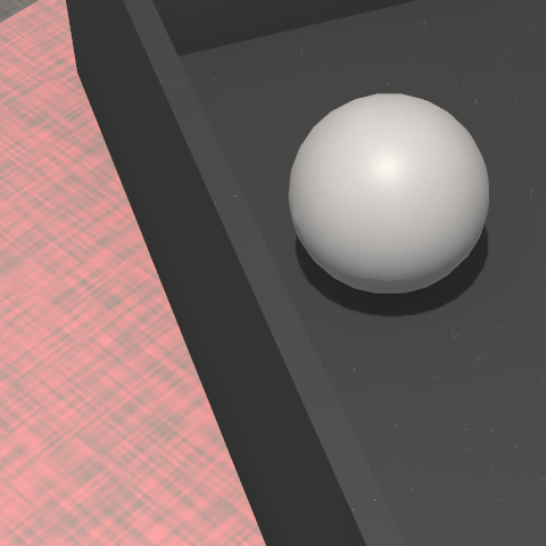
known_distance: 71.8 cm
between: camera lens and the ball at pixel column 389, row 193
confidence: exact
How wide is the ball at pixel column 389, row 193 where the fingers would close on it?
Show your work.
Depth = 71.8 cm, as given
Edges: (289, 193), (488, 193)
Apparent size = 488 - 289 = 199 px
Focal length: about 1710 px
Actual size = depth * apparent size / focal length = 71.8 * 199 / 1710 = 8.4 cm
